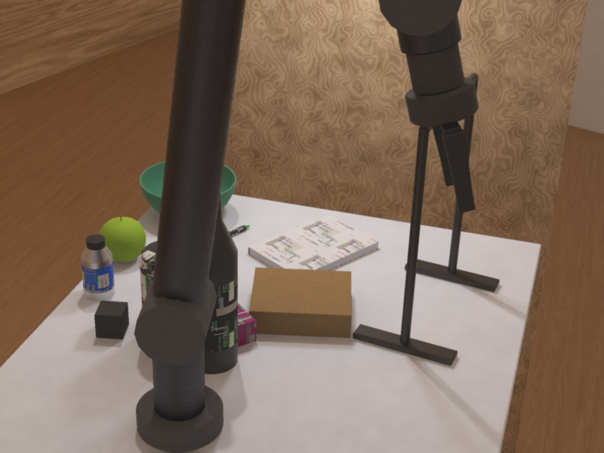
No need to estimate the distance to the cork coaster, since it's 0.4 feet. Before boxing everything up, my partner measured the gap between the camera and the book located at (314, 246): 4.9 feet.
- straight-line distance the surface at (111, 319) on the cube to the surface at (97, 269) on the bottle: 0.3 feet
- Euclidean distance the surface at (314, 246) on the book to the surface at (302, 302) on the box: 0.6 feet
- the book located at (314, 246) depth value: 4.9 feet
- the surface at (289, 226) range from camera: 5.2 feet
